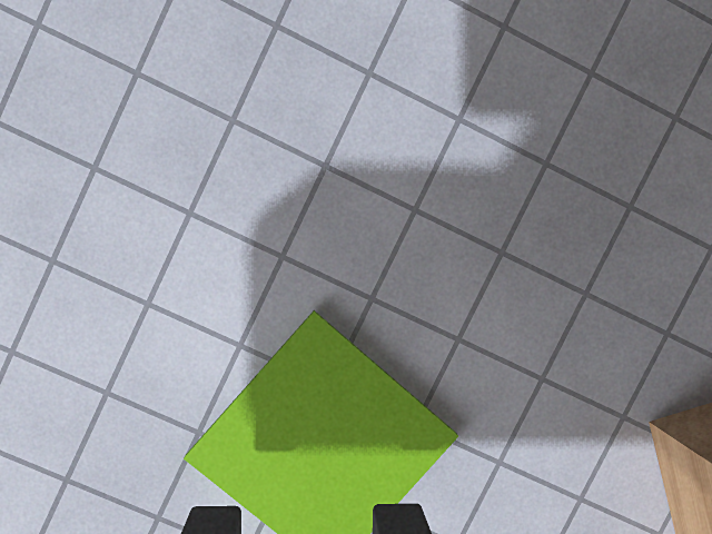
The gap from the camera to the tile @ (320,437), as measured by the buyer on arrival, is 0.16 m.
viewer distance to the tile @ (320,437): 0.16 m
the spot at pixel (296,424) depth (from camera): 0.159 m
